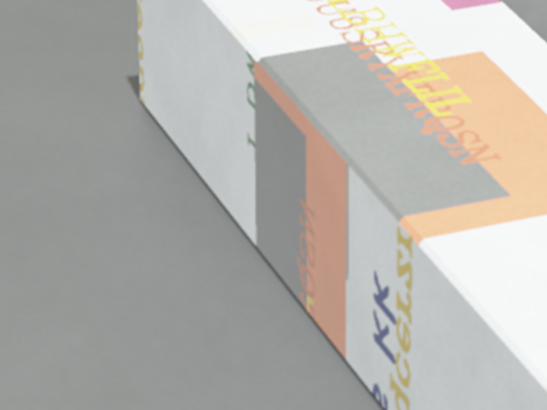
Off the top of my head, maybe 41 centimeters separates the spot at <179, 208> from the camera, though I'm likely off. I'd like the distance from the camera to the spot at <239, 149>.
54.5 centimeters
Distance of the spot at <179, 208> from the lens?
56 centimeters
